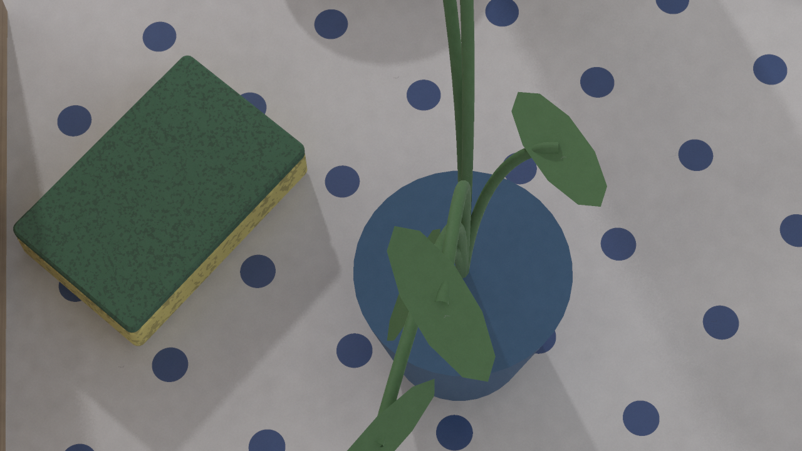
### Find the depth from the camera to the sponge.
776 millimetres

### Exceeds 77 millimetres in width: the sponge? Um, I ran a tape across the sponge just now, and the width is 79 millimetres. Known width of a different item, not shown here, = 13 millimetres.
yes

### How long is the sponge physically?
118 millimetres

